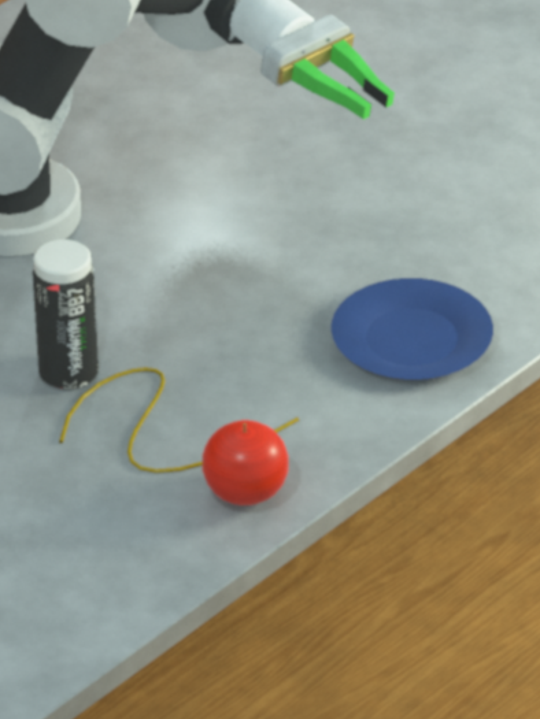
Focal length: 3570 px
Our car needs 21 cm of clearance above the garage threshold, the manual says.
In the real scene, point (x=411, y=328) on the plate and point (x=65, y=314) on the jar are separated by 37 cm, point to point.
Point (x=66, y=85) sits 363 cm from the camera.
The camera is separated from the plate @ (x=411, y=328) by 362 cm.
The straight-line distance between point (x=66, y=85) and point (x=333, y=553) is 87 cm.
